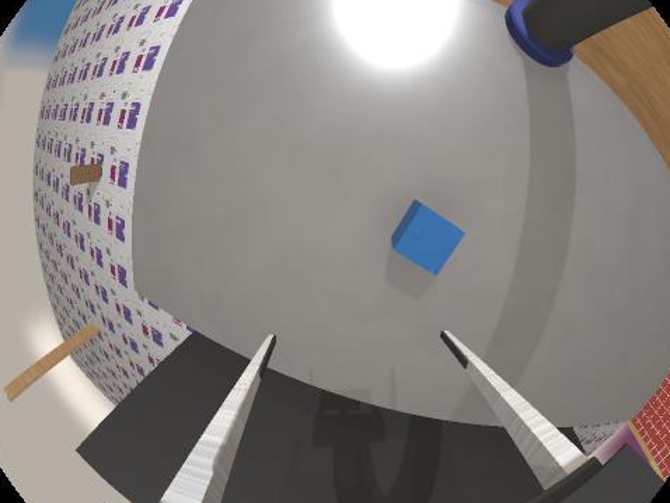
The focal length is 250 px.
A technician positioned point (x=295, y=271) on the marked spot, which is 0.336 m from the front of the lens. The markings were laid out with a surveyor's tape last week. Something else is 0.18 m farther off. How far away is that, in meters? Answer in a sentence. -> That comes to 0.516 m.
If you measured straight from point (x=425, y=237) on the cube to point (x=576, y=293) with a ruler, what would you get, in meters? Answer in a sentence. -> The 3D distance between point (x=425, y=237) on the cube and point (x=576, y=293) comes to 0.321 m.
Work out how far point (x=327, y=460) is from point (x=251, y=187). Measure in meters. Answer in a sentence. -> The direct distance between point (x=327, y=460) and point (x=251, y=187) works out to 0.692 m.
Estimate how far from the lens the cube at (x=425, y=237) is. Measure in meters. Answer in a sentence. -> The z-distance from the camera to the cube at (x=425, y=237) is 0.239 m.
